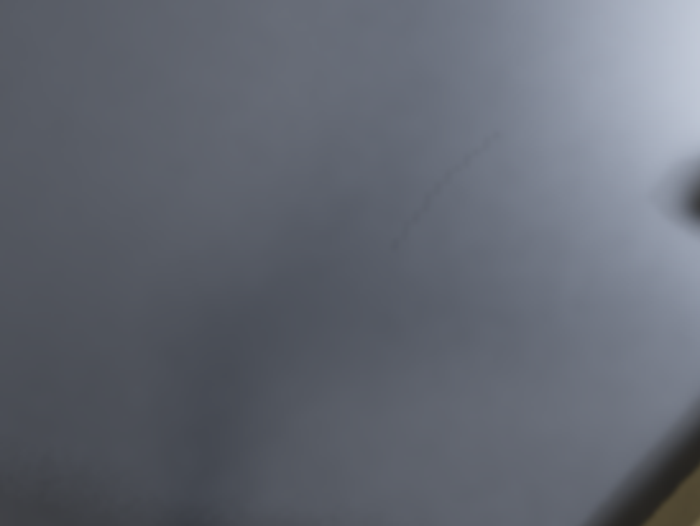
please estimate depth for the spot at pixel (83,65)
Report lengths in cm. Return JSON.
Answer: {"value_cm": 9.7}
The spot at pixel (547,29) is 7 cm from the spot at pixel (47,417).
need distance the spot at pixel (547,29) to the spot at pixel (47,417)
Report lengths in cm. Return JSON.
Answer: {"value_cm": 7}
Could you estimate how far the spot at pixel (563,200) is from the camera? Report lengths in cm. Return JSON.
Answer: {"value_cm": 9.7}
